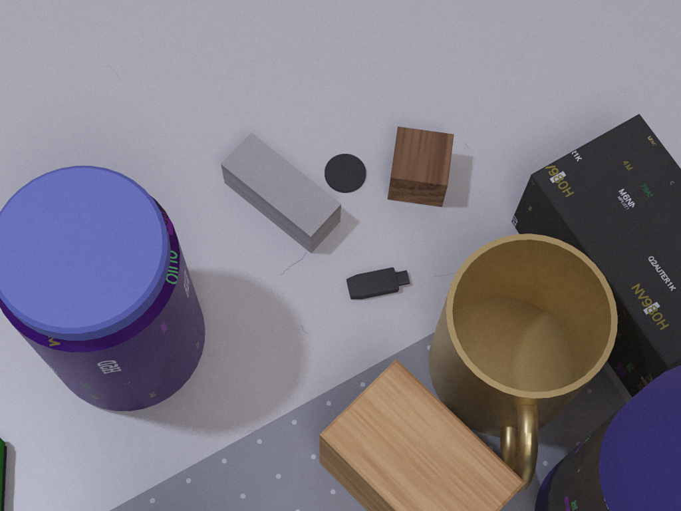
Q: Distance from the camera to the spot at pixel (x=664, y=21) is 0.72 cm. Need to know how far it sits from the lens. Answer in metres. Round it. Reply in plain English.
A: 0.72 cm can't be right. It looks like about 0.72m.
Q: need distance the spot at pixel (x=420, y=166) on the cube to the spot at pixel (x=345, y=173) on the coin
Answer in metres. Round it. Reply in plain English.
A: My estimate is 0.05m.
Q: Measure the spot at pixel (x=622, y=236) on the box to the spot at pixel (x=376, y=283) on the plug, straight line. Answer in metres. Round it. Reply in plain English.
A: My estimate is 0.14m.
